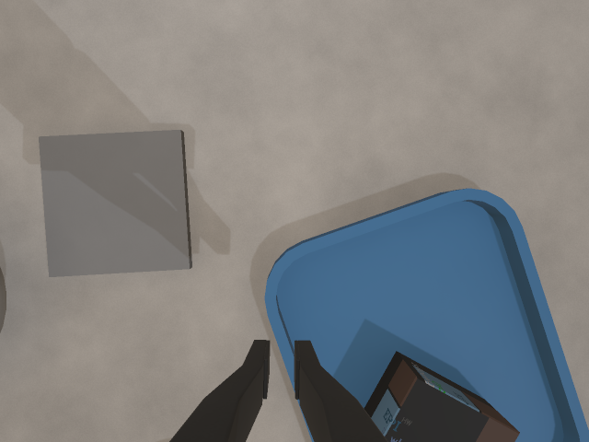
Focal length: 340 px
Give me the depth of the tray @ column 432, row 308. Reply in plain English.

That's 9 inches.

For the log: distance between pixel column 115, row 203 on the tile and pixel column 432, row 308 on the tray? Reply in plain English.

Roughly 9 inches.

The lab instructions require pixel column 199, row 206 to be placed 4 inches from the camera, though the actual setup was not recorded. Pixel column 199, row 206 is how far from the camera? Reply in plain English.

Roughly 9 inches.

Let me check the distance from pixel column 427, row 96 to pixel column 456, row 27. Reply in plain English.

Somewhere around 2 inches.

